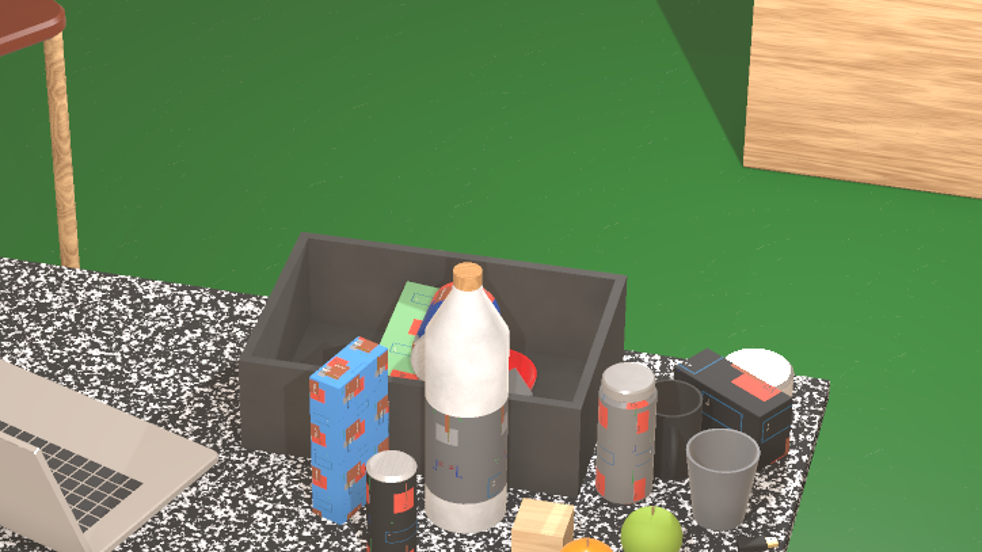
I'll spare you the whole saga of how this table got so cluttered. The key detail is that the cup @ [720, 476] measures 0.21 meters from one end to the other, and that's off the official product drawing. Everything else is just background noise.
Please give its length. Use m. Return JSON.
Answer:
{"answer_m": 0.21}
